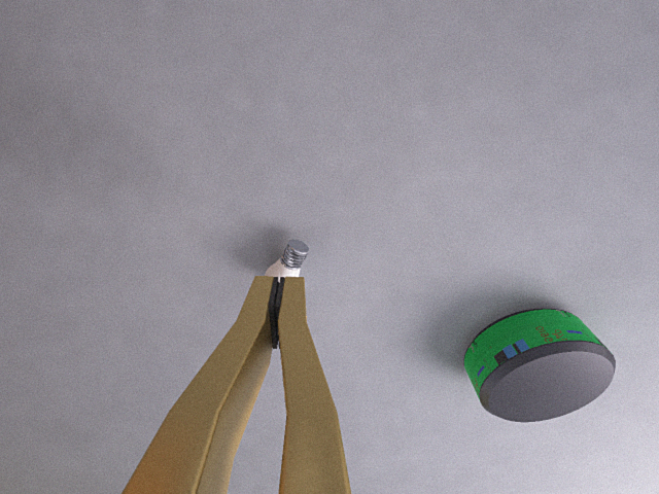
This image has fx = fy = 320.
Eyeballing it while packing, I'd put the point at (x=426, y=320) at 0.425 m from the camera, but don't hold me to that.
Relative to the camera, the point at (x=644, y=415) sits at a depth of 0.297 m.
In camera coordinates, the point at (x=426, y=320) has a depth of 0.215 m.
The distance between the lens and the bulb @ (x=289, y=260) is 0.166 m.
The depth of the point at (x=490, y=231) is 0.178 m.
